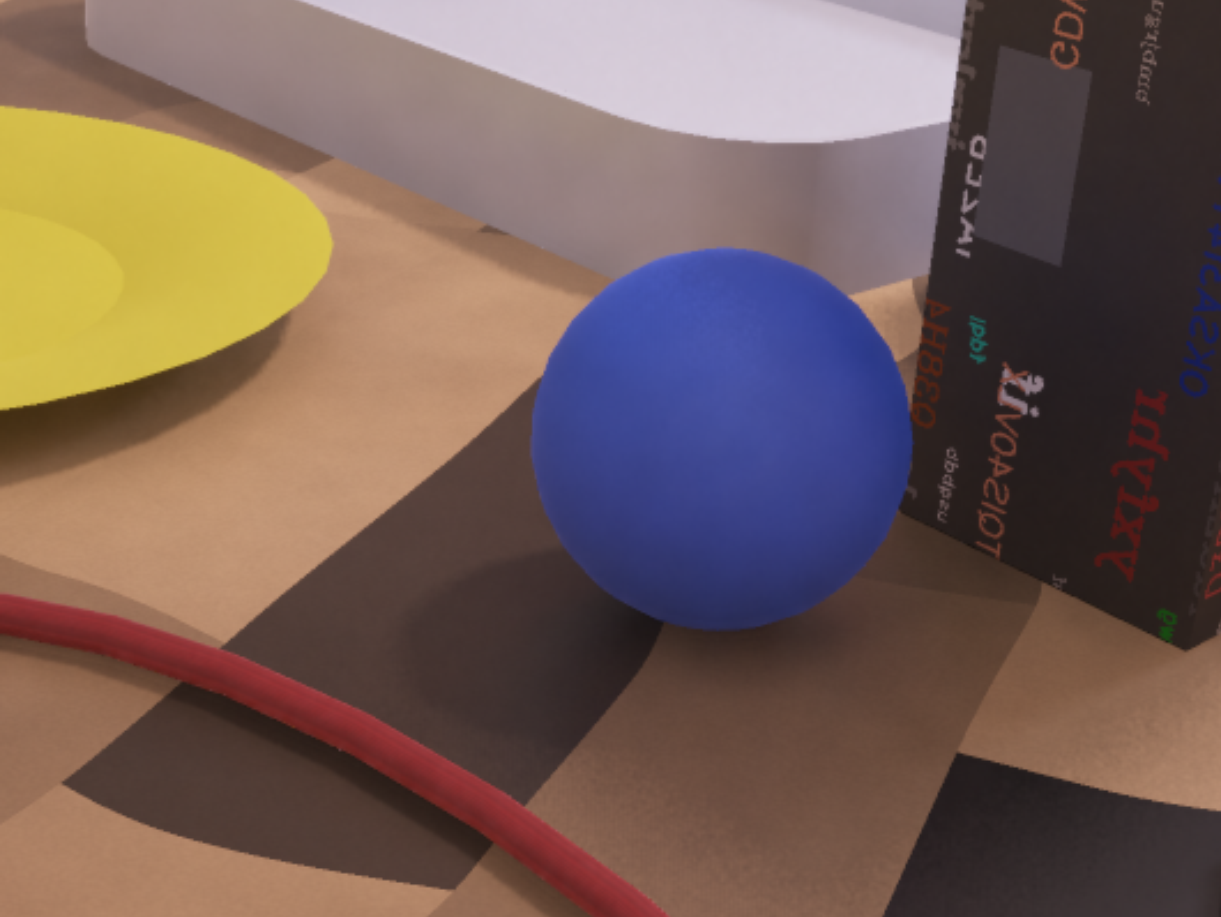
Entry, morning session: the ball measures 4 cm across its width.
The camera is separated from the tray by 49 cm.
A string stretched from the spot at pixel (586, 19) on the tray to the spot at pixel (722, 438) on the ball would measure 31 cm.
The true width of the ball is 4 cm.
